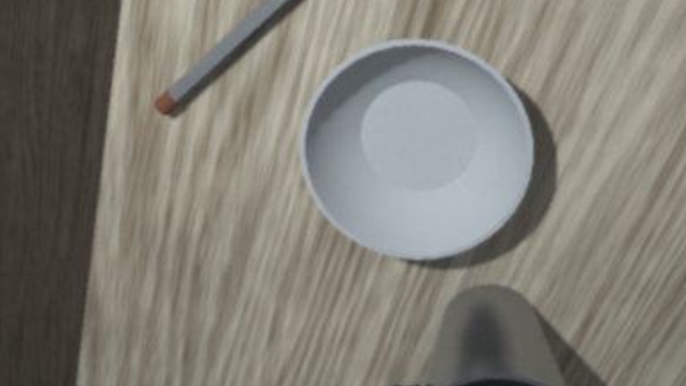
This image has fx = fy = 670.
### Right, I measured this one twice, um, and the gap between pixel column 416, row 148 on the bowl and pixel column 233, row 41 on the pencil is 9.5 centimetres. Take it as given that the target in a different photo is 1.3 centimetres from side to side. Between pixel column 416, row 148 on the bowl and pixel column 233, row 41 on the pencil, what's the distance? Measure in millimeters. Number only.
95

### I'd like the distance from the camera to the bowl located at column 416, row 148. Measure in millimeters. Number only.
317

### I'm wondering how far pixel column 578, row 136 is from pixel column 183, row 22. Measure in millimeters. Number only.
188

